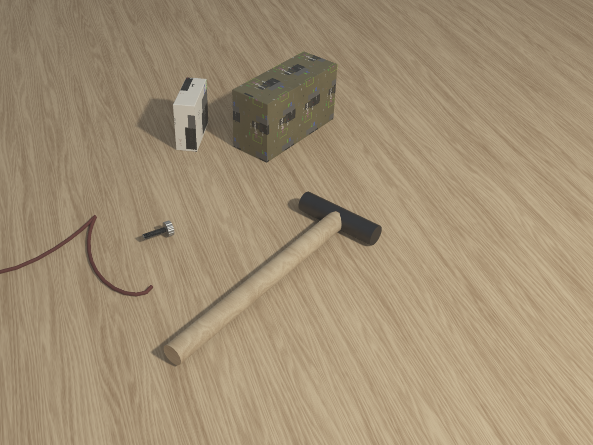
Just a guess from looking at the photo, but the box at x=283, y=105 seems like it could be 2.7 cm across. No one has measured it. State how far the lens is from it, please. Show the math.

Physical size ~ 11.1 cm
Endpoints: (267, 71), (303, 138)
Size in the image = sqrt((303 - 267)**2 + (138 - 71)**2) = 76 px
Focal length ~ 750 px
Depth = focal length * physical size / size in the image = 750 * 11.1 / 76 = 109.5 cm
